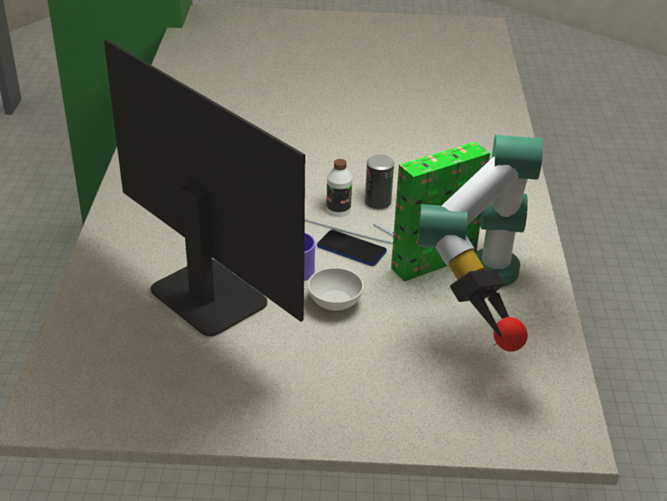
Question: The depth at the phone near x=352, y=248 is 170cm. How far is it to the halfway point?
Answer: 85cm

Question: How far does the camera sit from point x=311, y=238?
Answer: around 163cm

